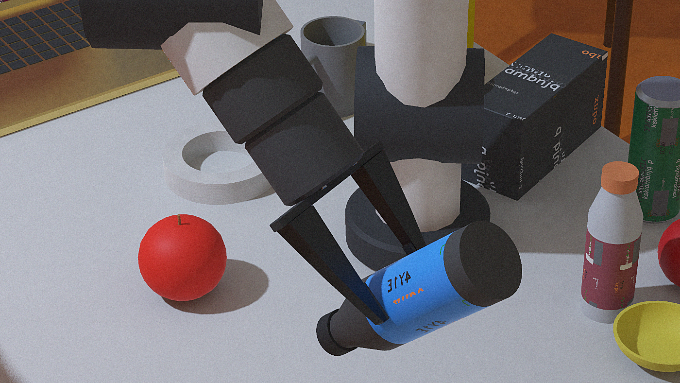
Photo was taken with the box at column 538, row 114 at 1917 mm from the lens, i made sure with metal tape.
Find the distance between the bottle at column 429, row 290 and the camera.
About 1247 mm.
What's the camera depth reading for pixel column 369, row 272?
About 1836 mm.
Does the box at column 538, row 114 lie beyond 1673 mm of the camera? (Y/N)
Y.
